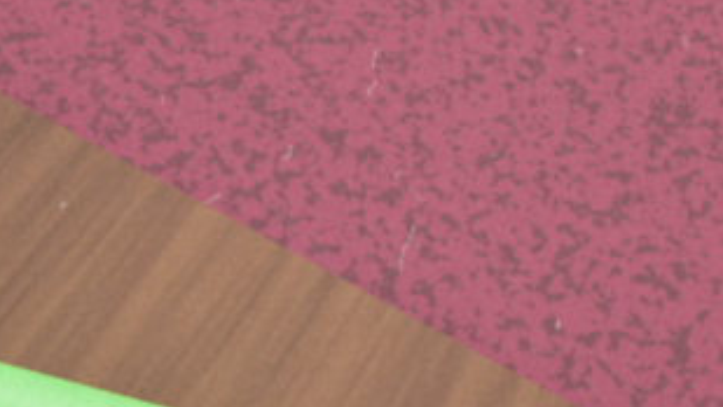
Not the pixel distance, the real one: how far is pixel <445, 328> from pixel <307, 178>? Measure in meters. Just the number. 0.041
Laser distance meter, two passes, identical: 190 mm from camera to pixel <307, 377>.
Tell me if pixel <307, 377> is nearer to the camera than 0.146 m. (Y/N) N
